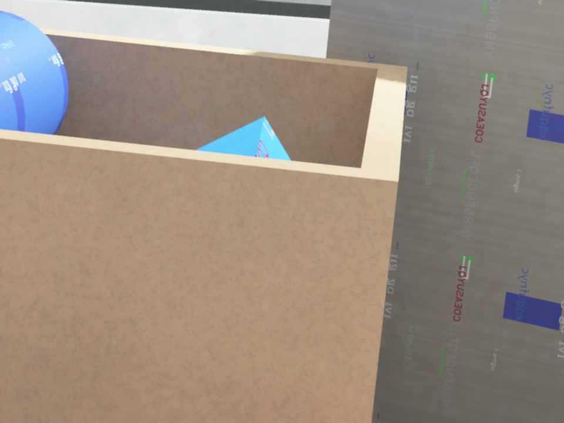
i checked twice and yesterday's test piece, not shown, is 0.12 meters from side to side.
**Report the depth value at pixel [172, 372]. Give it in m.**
0.579

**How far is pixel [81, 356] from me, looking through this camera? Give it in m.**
0.58

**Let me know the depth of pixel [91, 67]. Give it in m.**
0.75

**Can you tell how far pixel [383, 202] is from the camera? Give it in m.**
0.56

